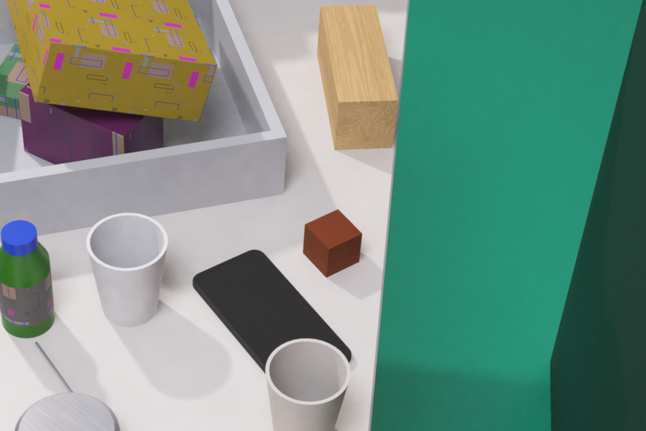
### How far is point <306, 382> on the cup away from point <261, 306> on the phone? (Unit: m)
0.12

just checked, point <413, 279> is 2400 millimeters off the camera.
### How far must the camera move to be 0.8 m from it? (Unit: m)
1.6

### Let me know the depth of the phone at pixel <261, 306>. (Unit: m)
1.4

